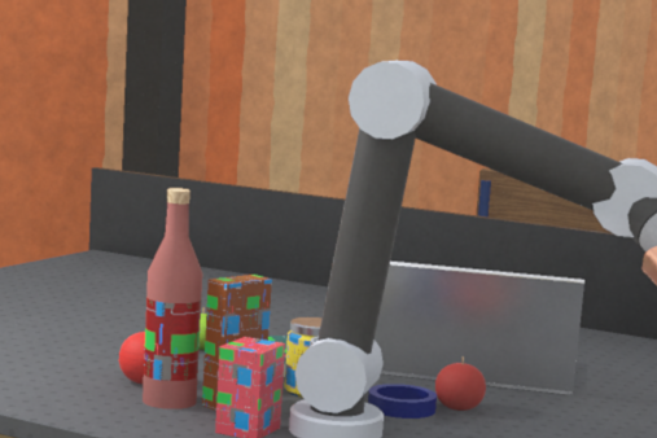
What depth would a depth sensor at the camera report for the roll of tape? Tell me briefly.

2.03 m from the camera.

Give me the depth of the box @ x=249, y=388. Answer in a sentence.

That's 1.88 m.

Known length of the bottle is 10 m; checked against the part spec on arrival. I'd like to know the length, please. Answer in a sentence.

Roughly 0.3 m. The 10 m figure must have the wrong number or unit.

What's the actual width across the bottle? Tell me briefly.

Something like 0.07 m.

